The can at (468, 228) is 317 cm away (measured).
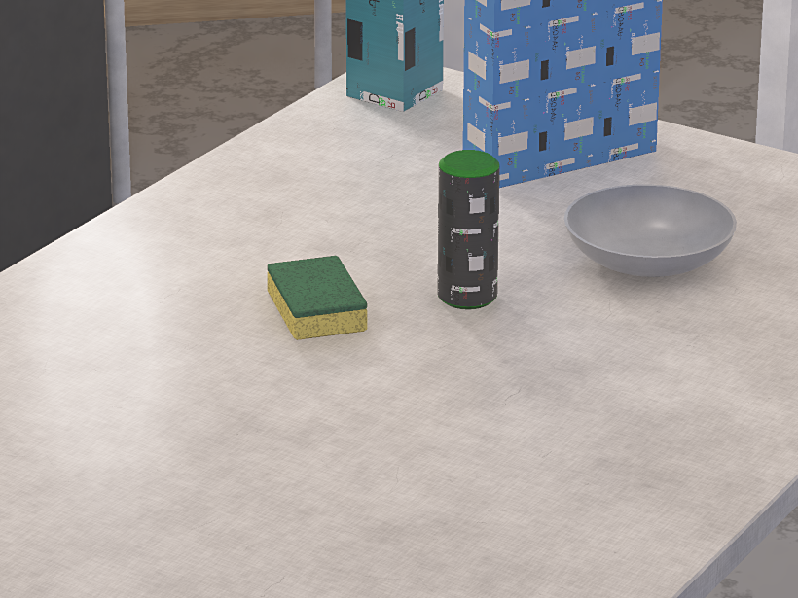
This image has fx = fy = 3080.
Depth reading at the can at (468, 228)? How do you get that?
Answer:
Distance = 317.0 cm (as stated)
No estimate is needed, so the answer is 317.0 cm.
